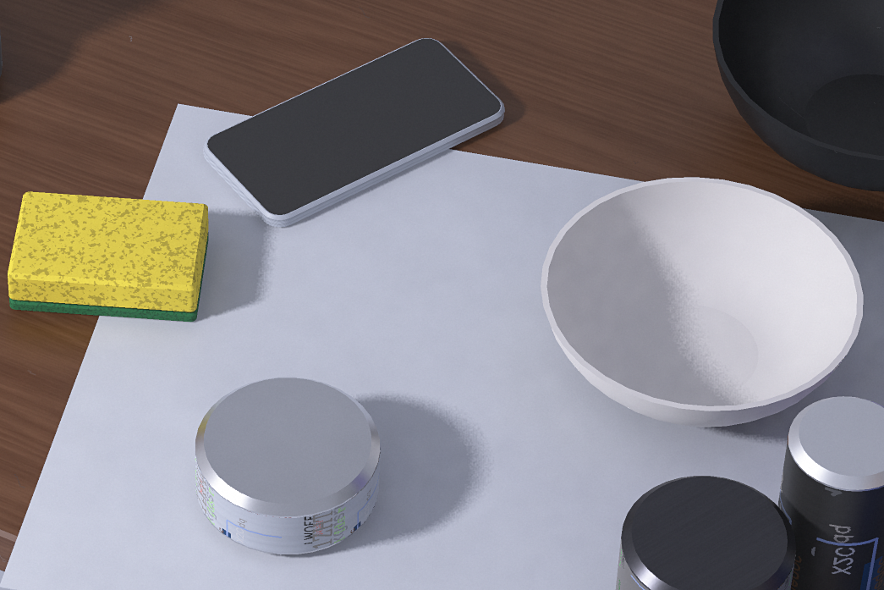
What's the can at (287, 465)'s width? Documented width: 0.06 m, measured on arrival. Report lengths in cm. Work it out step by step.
True span = 6.0 cm (as stated)
So the width is 6.0 cm.
